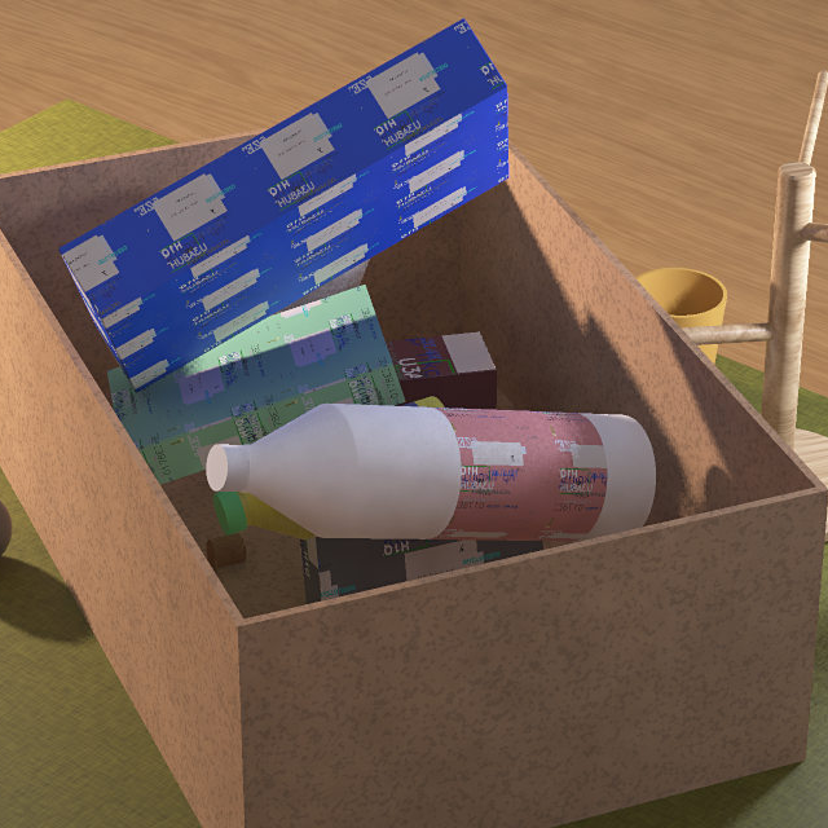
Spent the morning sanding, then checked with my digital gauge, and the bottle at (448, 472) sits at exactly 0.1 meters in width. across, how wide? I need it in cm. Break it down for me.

Real span ≈ 10.0 cm (as stated)
No estimate is needed, so the answer is 10.0 cm.
